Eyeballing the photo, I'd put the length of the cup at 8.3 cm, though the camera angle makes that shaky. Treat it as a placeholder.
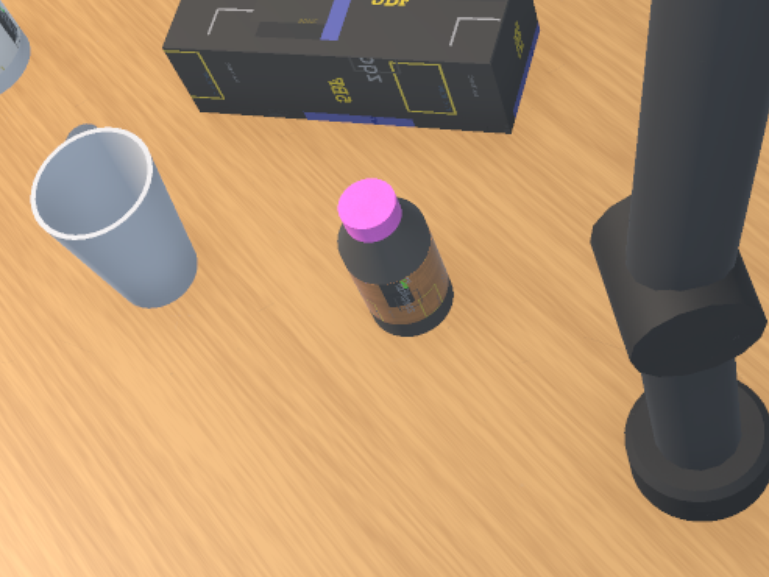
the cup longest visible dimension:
11.2 cm
